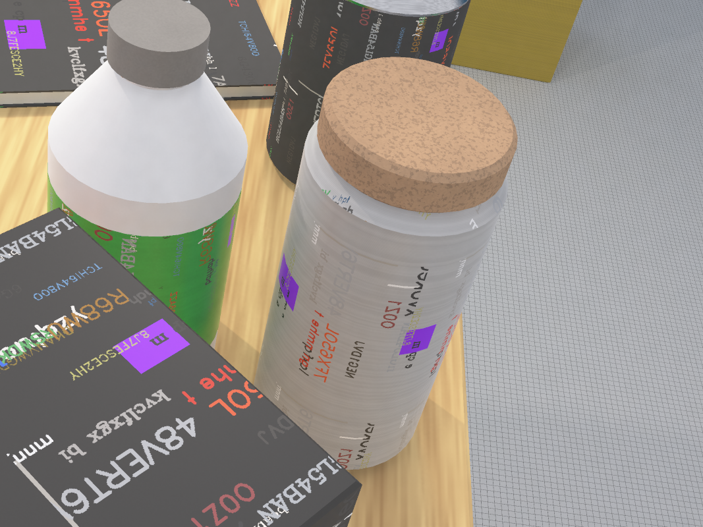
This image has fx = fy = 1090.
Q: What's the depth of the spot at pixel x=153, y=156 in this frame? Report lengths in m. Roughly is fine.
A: Roughly 0.33 m
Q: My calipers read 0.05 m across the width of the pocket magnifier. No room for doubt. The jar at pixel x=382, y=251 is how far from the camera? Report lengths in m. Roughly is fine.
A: Roughly 0.32 m
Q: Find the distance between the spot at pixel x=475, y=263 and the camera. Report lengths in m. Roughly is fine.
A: Roughly 0.34 m
